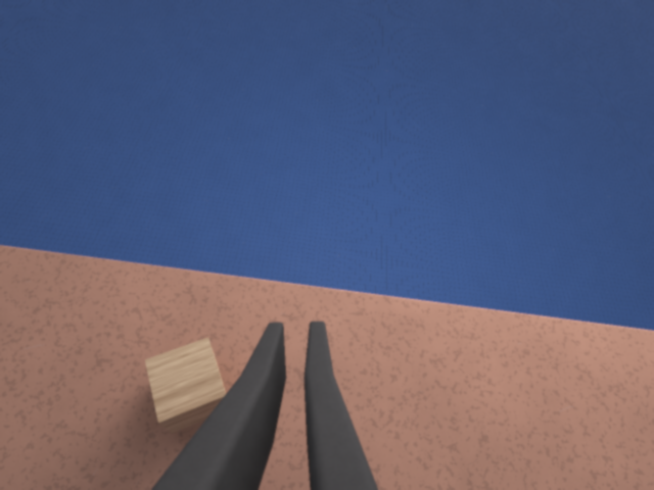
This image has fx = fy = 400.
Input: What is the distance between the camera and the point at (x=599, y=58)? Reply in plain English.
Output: It's 2.264 meters away.
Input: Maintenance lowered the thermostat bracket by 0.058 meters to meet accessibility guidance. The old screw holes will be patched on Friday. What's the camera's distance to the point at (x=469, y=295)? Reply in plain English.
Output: Roughly 1.296 meters.
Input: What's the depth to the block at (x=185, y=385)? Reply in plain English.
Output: Close to 0.249 meters.
